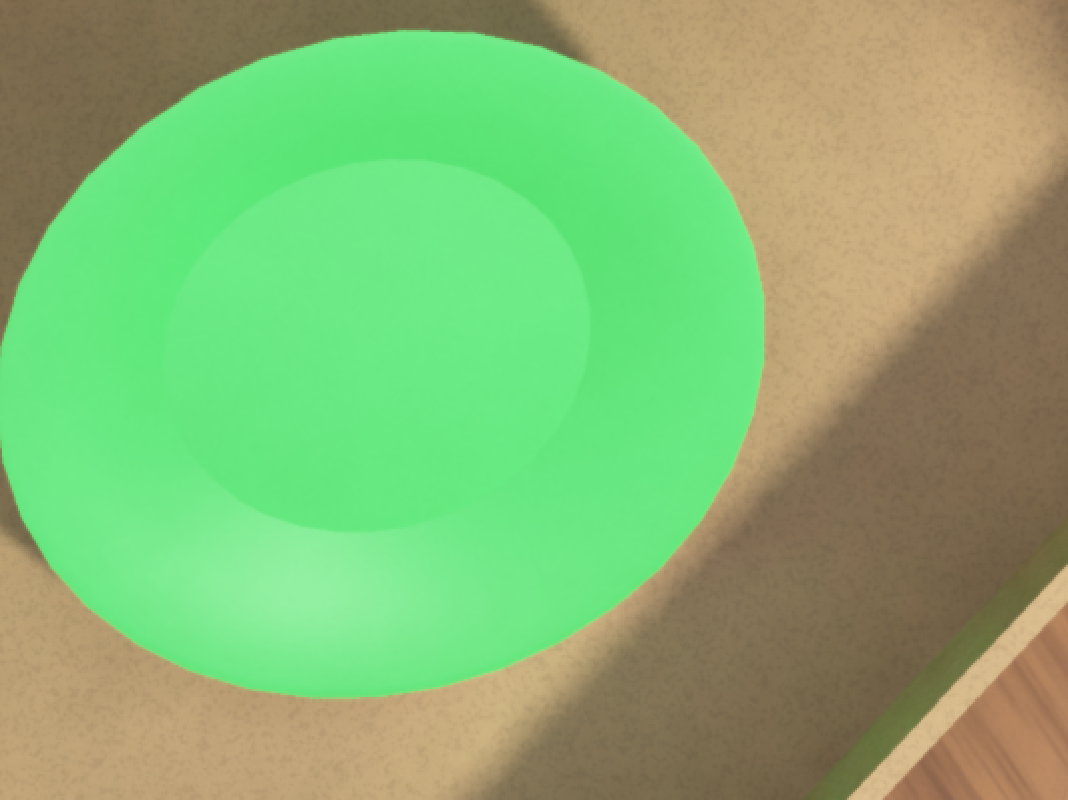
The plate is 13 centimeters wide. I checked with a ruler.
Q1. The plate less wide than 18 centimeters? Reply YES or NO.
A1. YES

